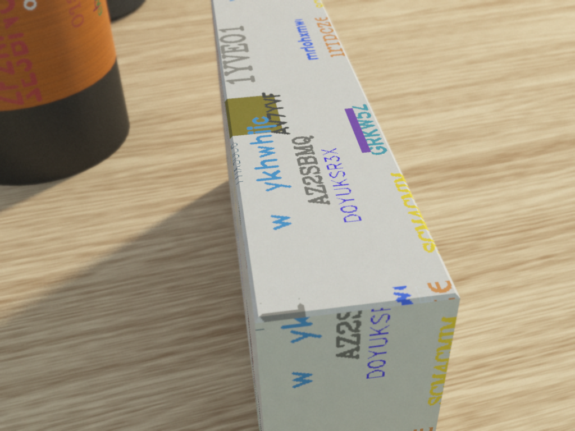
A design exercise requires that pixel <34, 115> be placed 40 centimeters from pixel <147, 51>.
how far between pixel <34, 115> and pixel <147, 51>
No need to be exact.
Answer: ~14 centimeters
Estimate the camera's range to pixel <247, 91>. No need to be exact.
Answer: ~20 centimeters
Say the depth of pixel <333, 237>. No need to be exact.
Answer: ~15 centimeters
